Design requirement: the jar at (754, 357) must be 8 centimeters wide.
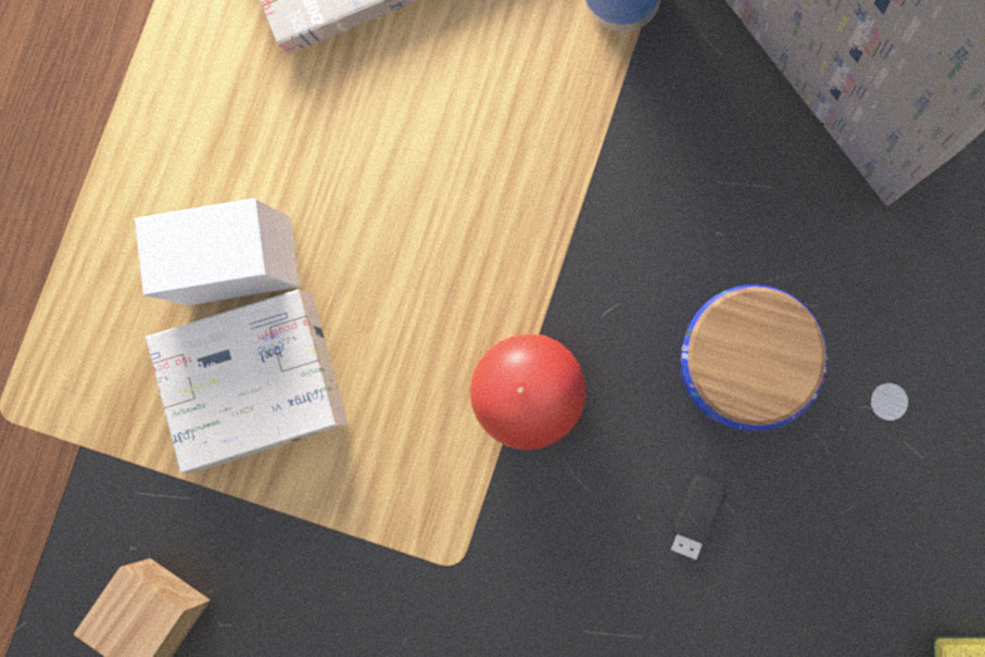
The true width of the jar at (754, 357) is 6.7 centimeters.
